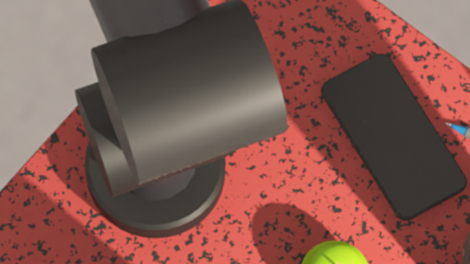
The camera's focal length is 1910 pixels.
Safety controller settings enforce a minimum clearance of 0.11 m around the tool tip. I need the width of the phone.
0.08 m
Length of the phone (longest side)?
0.16 m
